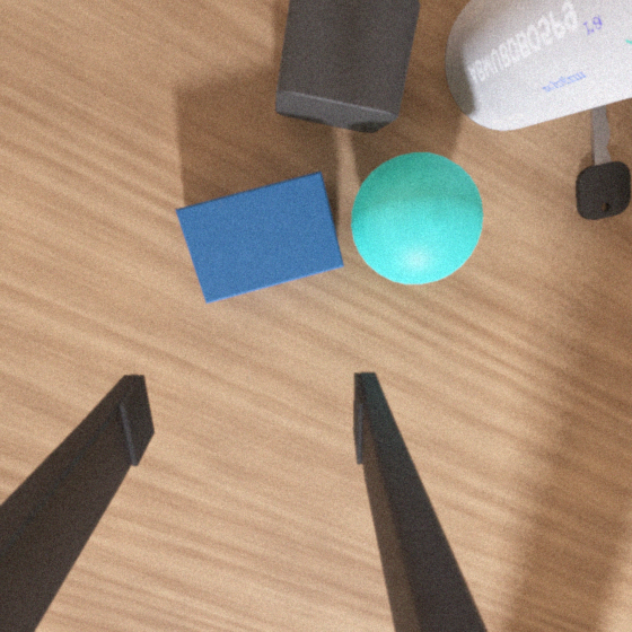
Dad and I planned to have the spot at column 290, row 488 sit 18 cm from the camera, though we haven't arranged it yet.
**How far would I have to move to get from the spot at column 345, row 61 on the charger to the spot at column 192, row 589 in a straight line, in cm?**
It's about 24.8 cm.

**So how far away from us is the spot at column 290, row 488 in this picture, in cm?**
Roughly 22.7 cm.

